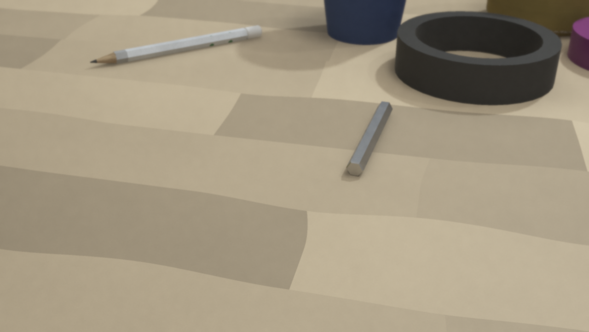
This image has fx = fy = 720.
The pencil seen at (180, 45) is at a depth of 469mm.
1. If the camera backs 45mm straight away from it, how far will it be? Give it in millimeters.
514mm.
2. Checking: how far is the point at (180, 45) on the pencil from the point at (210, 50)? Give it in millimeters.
21mm.
